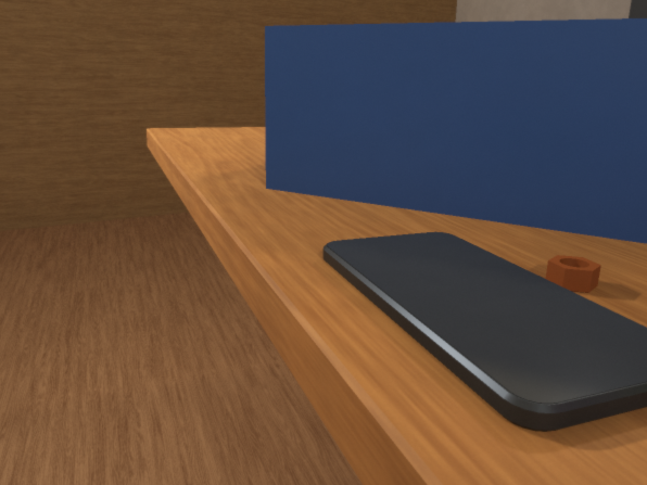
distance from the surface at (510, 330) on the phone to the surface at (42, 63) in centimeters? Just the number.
325.5

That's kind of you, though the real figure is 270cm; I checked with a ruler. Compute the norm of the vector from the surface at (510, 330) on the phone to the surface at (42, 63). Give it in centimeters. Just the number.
270

